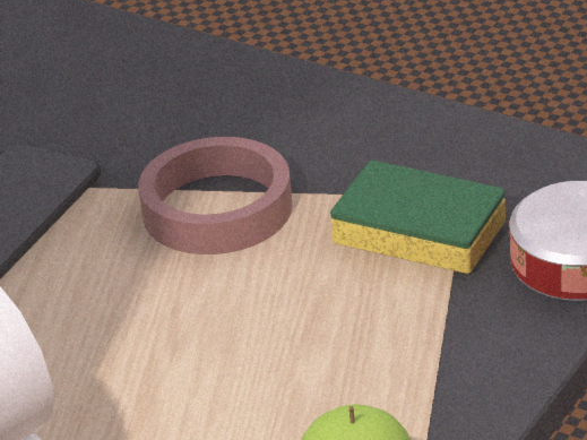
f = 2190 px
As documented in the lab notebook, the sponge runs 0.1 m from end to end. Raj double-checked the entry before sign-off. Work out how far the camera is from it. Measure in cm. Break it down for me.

True span ≈ 10.0 cm, as given
Opposite edges: (340, 199), (496, 233)
Span in pixels = √((496 − 340)² + (233 − 199)²) = 160 px
Distance = focal length × true span / span in pixels = 2190 × 10.0 / 160 = 136.9 cm
